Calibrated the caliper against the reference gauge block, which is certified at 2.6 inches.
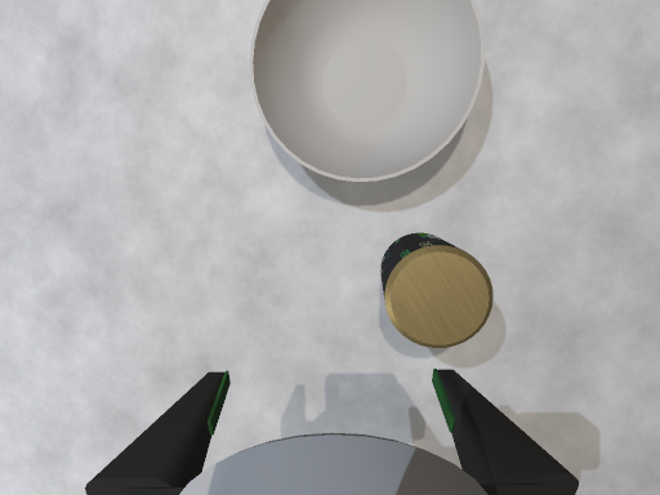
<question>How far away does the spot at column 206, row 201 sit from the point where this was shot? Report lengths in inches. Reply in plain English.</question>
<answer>I'd say 14.6 inches.</answer>
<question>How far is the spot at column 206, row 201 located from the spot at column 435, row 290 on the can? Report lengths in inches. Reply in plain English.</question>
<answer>About 9.8 inches, straight-line.</answer>
